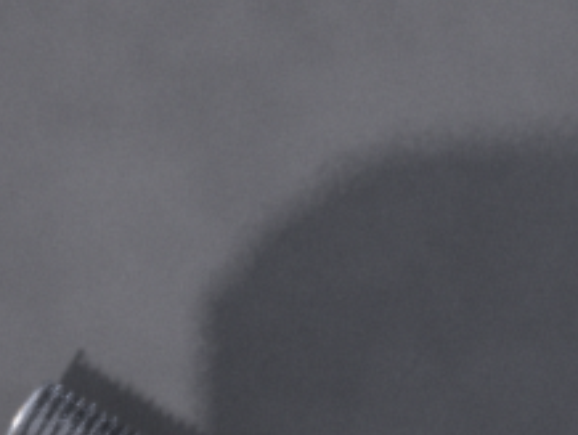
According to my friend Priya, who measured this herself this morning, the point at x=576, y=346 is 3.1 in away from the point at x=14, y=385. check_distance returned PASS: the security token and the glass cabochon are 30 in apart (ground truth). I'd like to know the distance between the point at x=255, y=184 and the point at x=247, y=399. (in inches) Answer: Roughly 1.2 in.
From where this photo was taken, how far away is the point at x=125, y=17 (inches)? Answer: Roughly 6.1 in.
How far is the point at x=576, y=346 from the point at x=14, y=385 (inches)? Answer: 3.1 in.
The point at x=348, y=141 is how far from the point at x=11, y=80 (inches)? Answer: Roughly 1.9 in.
